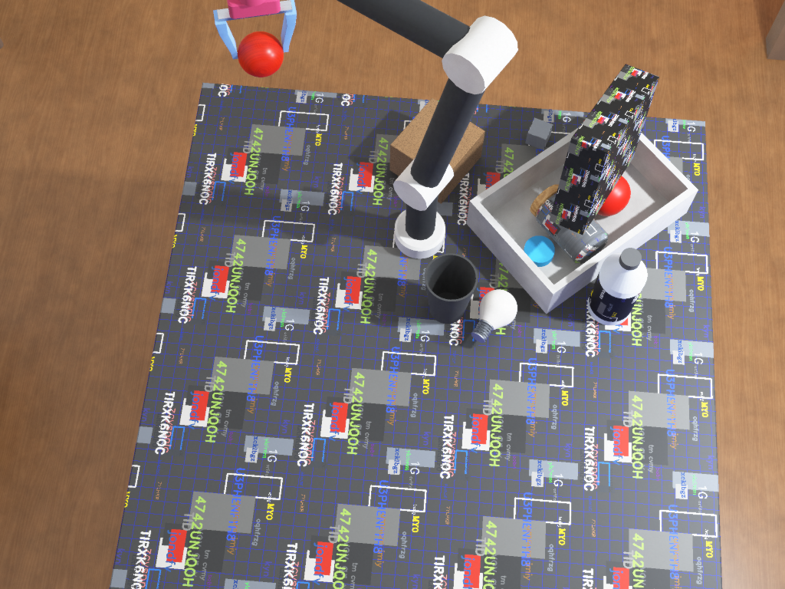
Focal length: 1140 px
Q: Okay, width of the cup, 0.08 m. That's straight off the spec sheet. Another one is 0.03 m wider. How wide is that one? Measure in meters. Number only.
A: 0.11
